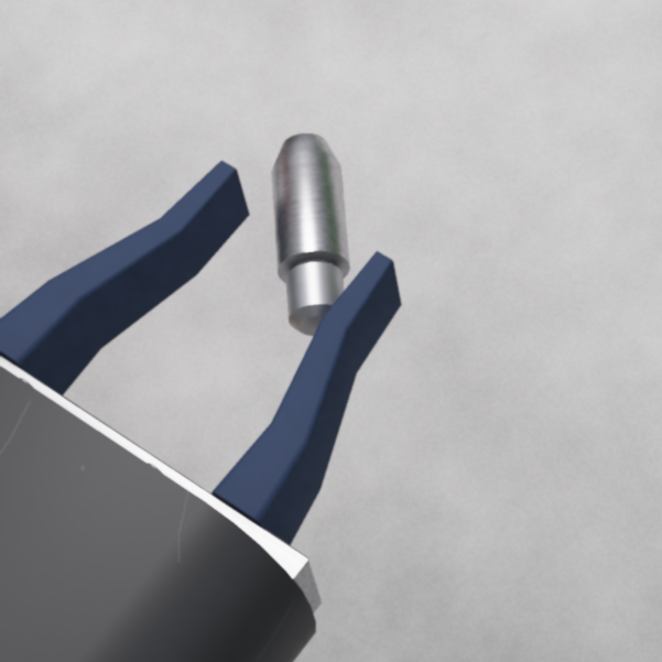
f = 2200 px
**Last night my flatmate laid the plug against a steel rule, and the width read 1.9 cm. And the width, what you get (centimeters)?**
1.9 cm.

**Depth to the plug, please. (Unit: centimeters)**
59 cm.

